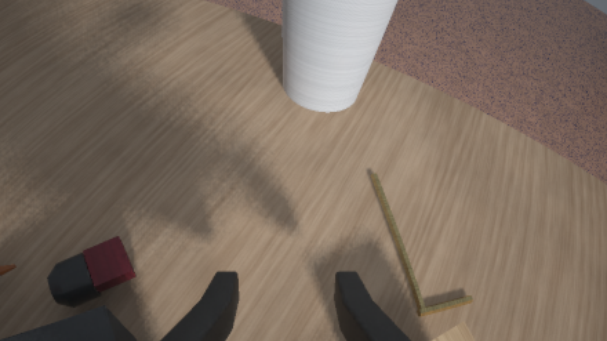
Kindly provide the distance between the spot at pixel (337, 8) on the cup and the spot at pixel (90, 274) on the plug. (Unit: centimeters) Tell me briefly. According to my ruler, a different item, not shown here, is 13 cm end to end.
About 16.4 cm apart.

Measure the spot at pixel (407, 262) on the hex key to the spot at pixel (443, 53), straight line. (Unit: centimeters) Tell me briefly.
~172.3 cm

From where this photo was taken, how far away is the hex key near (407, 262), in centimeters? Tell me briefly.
17.5 cm from the camera.

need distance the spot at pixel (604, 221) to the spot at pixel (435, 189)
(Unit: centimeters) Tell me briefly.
~14.3 cm

